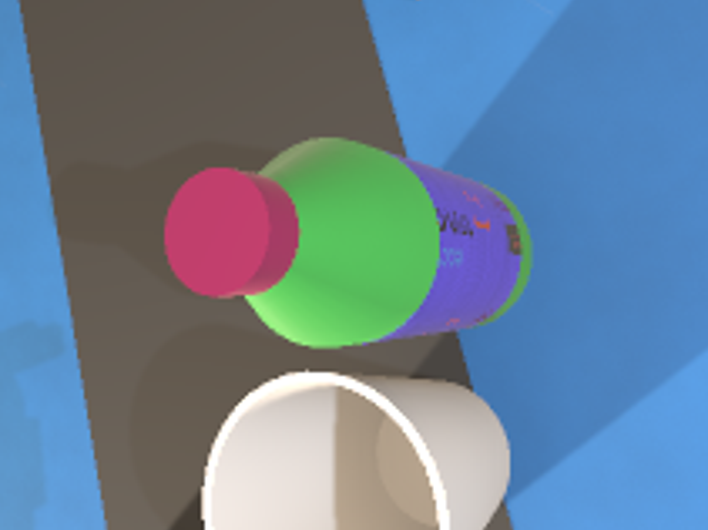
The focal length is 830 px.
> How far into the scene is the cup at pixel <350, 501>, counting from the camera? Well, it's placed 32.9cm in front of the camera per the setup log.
32.9cm.
